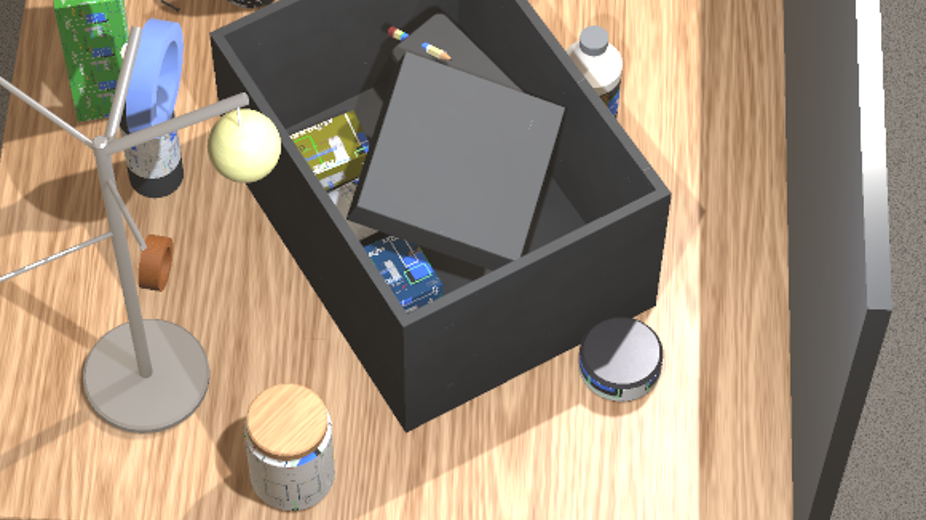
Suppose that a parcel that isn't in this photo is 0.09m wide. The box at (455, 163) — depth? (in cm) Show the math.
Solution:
True span ≈ 17.5 cm
Edge pixels: (373, 135), (540, 191)
Apparent span = √((540 - 373)² + (191 - 135)²) = 176 px
Focal length ≈ 2620 px
Distance from the camera = focal length · true span / apparent span = 2620 · 17.5 / 176 = 260.5 cm
